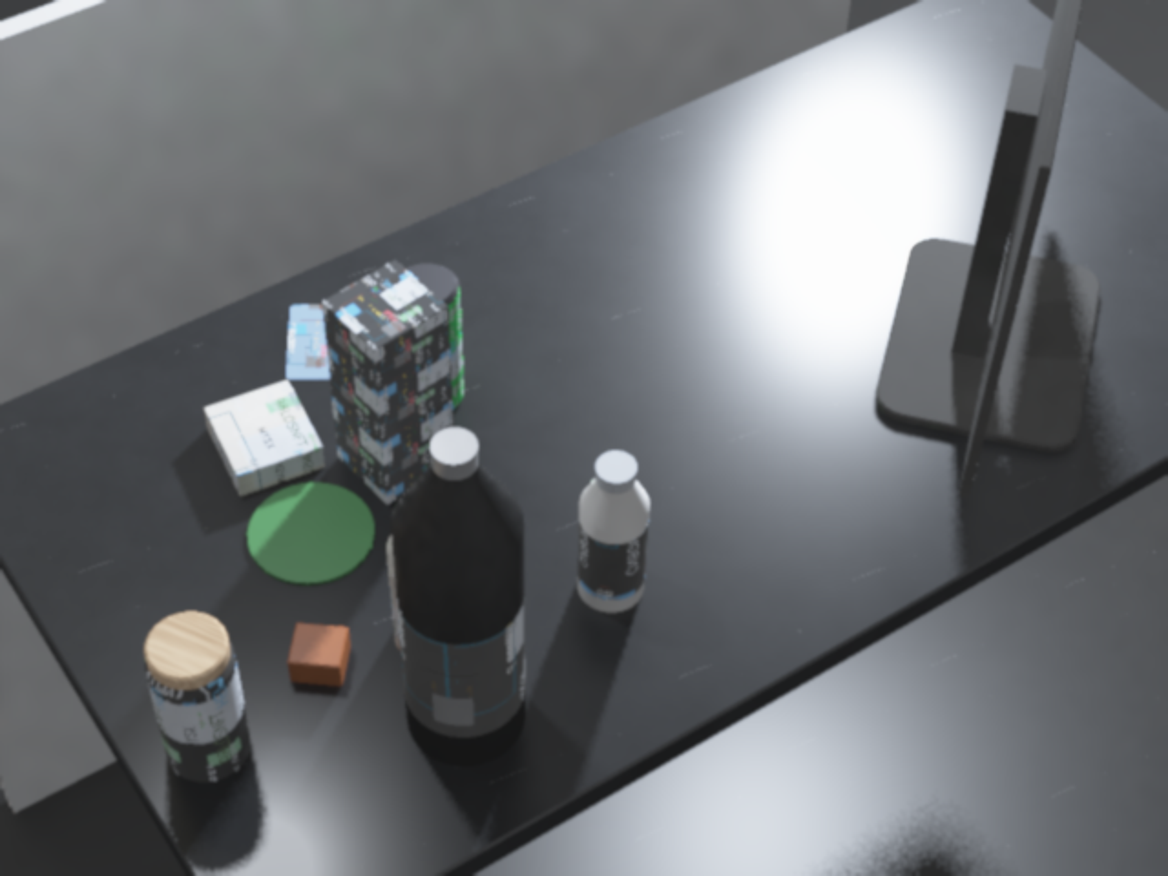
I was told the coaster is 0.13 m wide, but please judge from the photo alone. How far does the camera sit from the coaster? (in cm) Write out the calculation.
Physical size ≈ 9.8 cm
Opposite edges: (249, 534), (373, 534)
Apparent size = 373 - 249 = 124 px
Focal length ≈ 2110 px
Distance from the camera = focal length * physical size / apparent size = 2110 * 9.8 / 124 = 166.8 cm
